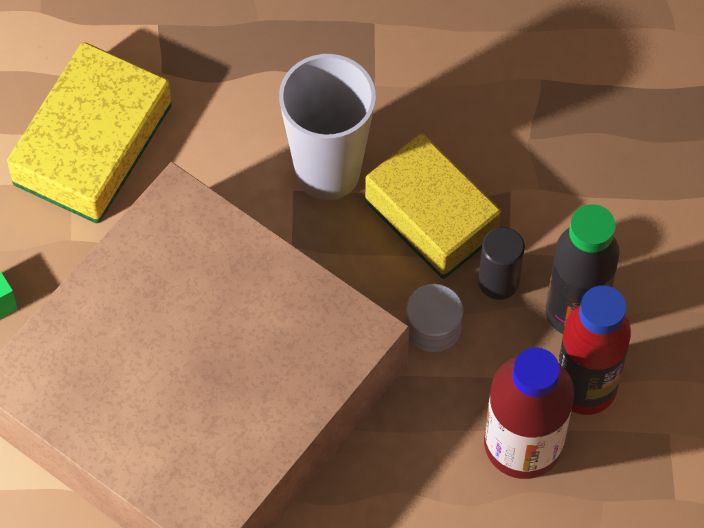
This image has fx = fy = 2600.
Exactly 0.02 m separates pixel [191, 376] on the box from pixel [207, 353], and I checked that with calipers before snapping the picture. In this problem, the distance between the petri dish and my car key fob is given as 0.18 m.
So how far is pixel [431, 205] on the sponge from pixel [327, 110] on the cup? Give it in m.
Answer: 0.11
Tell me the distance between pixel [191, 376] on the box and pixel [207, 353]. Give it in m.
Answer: 0.02
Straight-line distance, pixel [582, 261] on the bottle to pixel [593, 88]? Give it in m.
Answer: 0.23
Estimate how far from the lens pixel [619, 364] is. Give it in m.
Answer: 1.81
